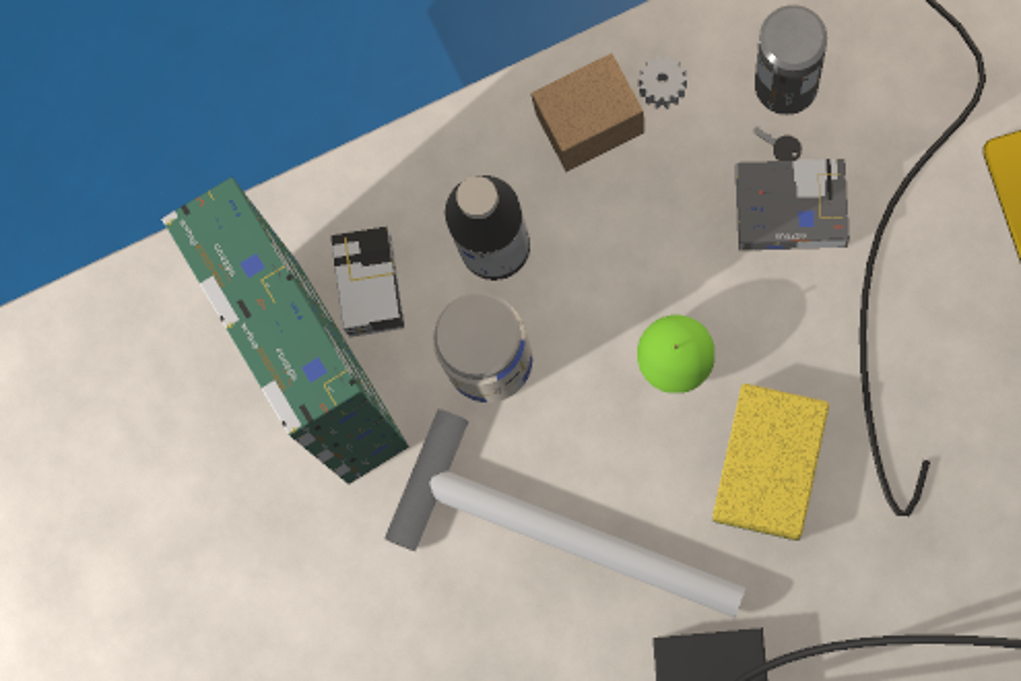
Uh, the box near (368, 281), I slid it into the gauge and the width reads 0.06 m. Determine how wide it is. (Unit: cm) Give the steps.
Real size = 6.0 cm (given)
So the width is 6.0 cm.
